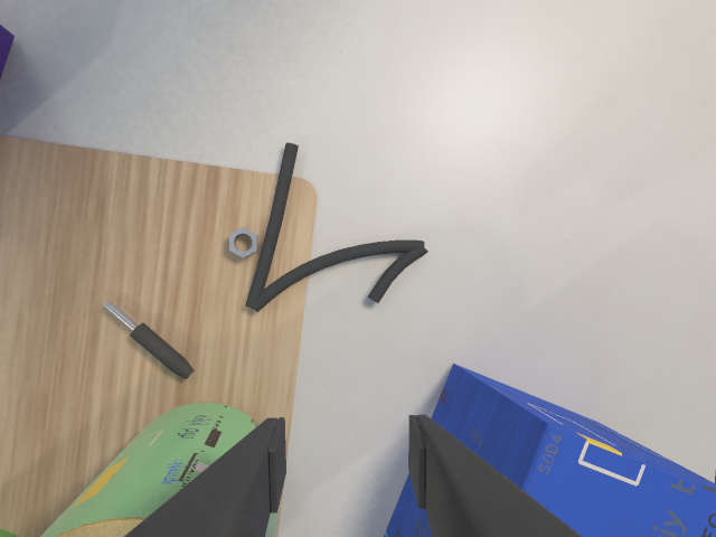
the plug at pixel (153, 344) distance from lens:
0.212 m
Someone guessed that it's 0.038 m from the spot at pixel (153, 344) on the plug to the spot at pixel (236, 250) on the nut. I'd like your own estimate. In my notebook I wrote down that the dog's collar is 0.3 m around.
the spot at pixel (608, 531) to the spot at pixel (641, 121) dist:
0.209 m
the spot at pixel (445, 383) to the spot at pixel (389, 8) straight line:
0.194 m
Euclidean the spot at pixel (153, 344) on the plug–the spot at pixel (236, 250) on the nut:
0.057 m
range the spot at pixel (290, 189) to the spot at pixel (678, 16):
0.236 m
